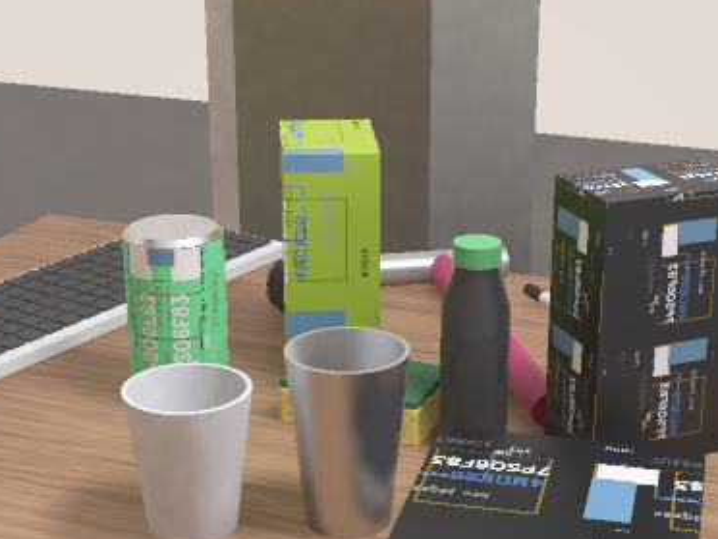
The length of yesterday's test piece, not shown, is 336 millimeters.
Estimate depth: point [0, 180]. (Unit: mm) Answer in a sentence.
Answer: Point [0, 180] has a depth from the camera of 5077 millimeters.
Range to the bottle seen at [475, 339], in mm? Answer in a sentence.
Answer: The camera sees the bottle seen at [475, 339] at a depth of 914 millimeters.
